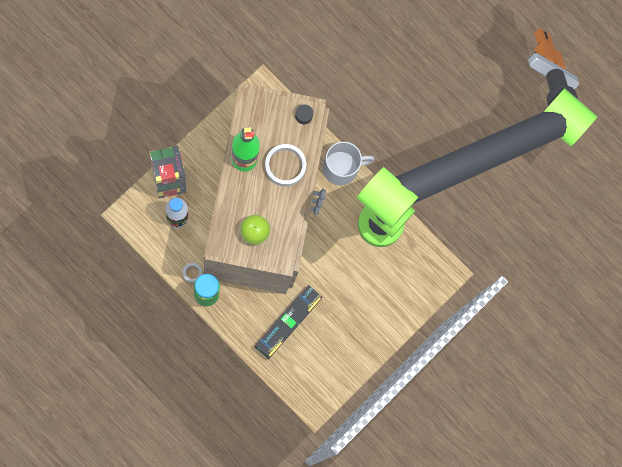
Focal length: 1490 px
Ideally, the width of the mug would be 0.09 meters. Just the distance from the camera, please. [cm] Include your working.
Physical span ~ 10.4 cm
Edge pixels: (326, 177), (357, 148)
Apparent span = sqrt((357 - 326)**2 + (177 - 148)**2) = 42 px
Depth = focal length * physical span / apparent span = 1490 * 10.4 / 42 = 369.0 cm
